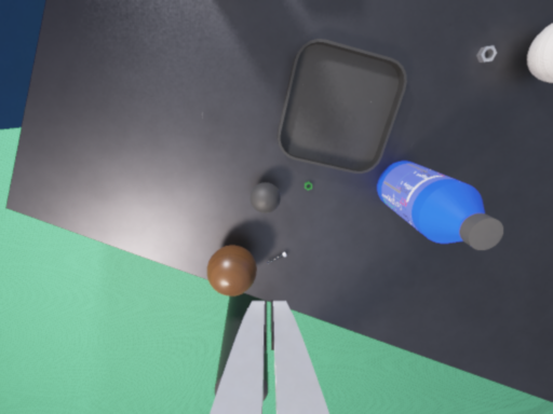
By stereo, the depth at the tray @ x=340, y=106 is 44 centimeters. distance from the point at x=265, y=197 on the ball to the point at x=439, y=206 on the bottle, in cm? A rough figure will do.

22 centimeters

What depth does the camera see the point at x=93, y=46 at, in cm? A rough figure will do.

40 centimeters.

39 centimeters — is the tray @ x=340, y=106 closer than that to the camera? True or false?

False.

